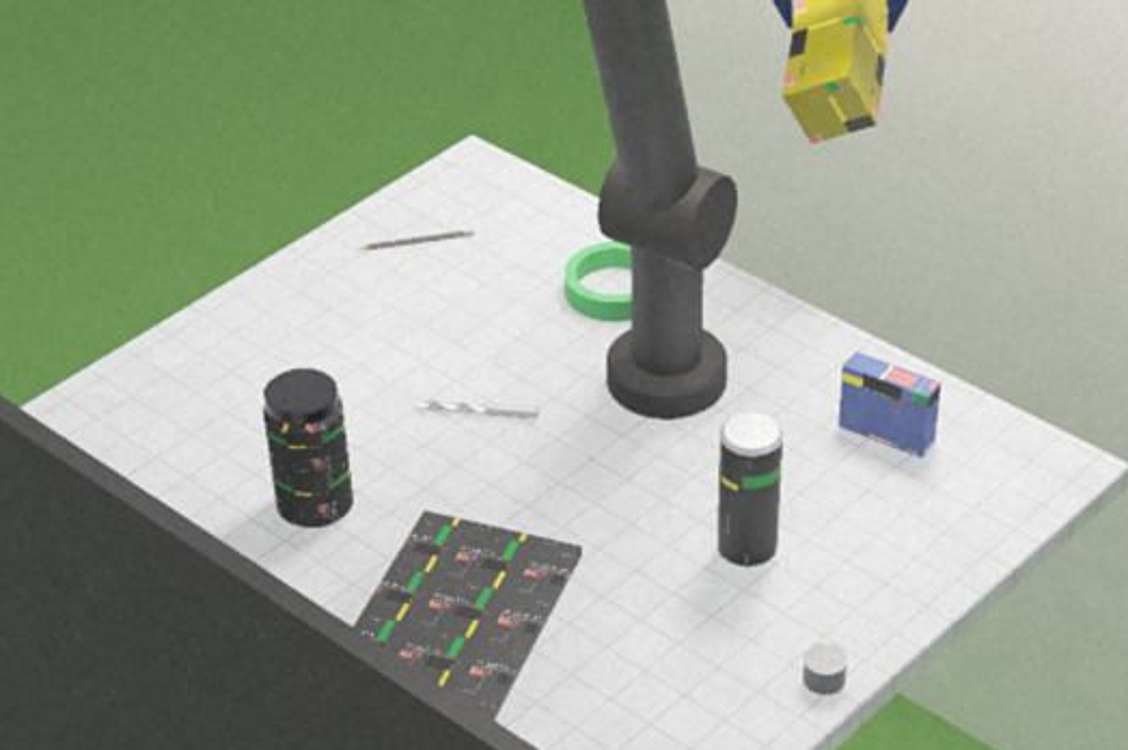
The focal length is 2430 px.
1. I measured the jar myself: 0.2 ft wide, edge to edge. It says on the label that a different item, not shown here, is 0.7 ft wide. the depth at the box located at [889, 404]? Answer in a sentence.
The camera is 6.6 ft from the box located at [889, 404].
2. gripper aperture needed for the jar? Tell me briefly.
0.2 ft wide.
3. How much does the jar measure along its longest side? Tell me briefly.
0.4 ft end to end.
